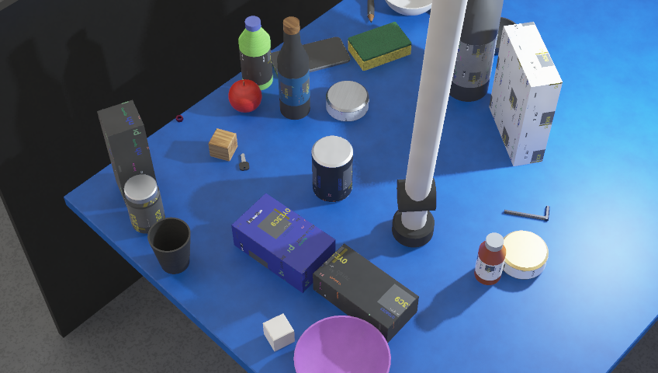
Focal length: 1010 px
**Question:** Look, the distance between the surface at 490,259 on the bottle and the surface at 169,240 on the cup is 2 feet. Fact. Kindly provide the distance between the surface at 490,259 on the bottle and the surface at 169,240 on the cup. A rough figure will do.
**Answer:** 2 feet

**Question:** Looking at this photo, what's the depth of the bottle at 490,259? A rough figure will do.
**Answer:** 6 feet

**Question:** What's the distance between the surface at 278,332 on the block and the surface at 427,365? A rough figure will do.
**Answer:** 1 foot

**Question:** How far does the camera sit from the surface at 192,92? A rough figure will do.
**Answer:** 9 feet

